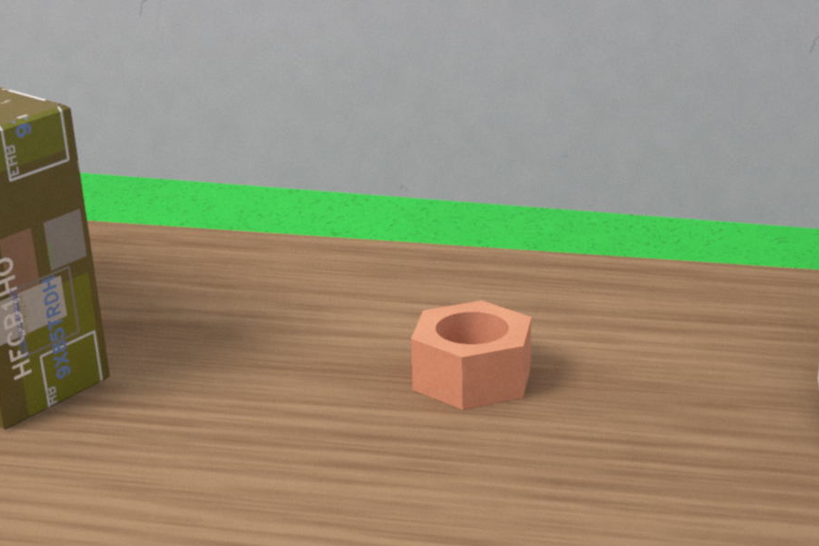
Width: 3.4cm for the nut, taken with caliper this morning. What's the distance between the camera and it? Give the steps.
True size ~ 3.4 cm (from the question)
Edge pixels: (411, 354), (529, 354)
Apparent size = 529 - 411 = 118 px
Focal length ~ 1470 px
Depth = focal length * true size / apparent size = 1470 * 3.4 / 118 = 42.4 cm
